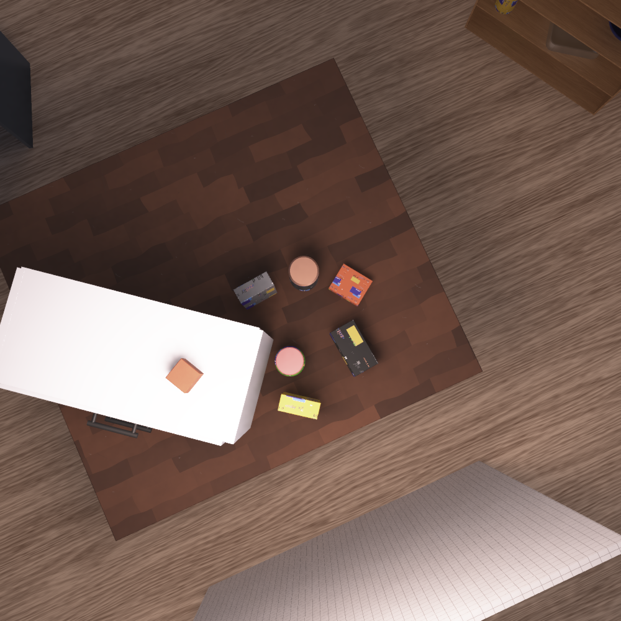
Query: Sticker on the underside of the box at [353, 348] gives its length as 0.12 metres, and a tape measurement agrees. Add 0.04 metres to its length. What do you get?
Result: 0.16 metres.
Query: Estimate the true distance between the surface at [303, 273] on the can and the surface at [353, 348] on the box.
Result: Approximately 0.21 metres.
